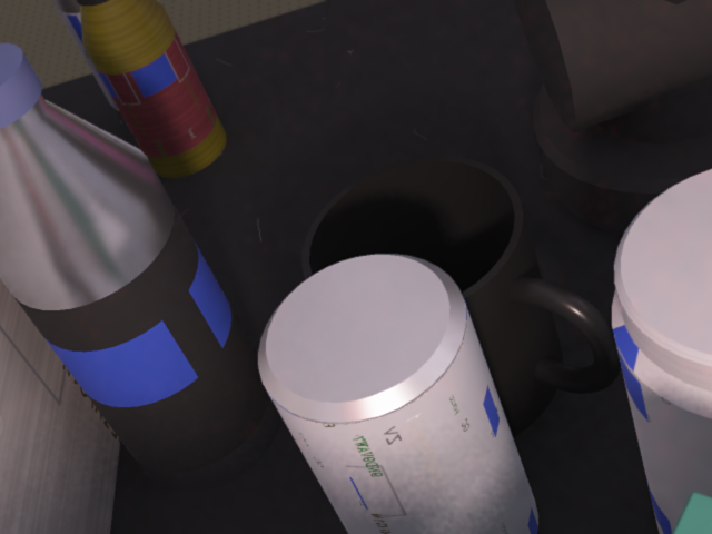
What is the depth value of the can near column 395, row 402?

33.3 centimeters

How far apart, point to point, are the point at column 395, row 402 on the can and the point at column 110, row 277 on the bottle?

12.3 centimeters

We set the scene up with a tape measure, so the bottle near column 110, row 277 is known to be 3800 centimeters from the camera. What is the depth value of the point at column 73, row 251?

39.3 centimeters

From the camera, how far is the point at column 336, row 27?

69.9 centimeters

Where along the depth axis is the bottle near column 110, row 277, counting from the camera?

I think there's been a mix-up: it looks like 40.4 centimeters, not 3800 centimeters.

